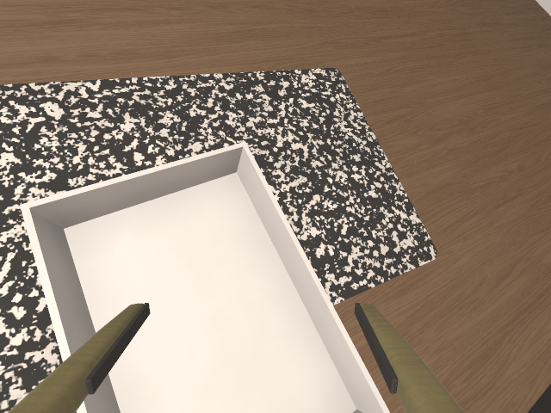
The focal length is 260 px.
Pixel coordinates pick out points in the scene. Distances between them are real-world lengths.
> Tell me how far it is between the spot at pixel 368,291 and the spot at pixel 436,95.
approximately 0.382 metres
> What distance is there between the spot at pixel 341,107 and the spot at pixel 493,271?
approximately 0.302 metres
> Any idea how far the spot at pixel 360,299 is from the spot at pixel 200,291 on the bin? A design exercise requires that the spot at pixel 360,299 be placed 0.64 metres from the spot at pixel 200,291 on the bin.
approximately 0.166 metres
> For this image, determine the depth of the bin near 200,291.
approximately 0.235 metres
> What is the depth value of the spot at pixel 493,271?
approximately 0.338 metres
